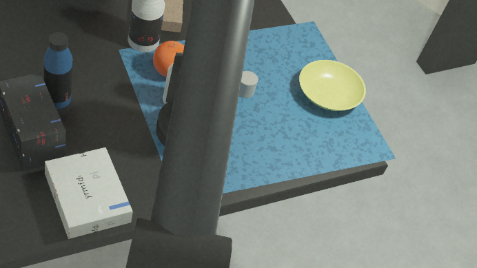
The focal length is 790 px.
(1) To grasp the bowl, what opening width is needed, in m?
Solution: Just about 0.12 meters.
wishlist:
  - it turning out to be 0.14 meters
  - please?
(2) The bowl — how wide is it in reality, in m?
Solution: That'd be about 0.12 meters.
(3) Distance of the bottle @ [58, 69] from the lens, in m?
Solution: Approximately 1.26 meters.
